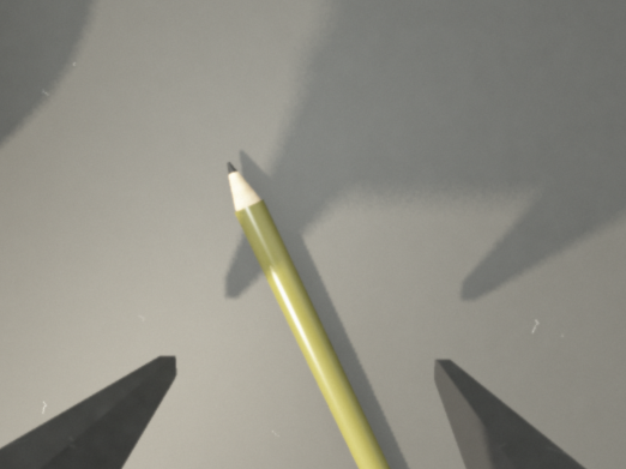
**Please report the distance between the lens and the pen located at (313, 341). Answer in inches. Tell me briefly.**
About 4.2 inches.

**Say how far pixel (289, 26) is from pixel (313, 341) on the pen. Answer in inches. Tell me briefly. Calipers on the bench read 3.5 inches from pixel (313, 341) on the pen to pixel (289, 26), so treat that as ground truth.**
Using the given value, 3.5 inches.

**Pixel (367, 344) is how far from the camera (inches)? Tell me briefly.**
4.5 inches from the camera.

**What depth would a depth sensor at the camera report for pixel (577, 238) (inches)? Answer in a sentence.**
The depth is 4.1 inches.

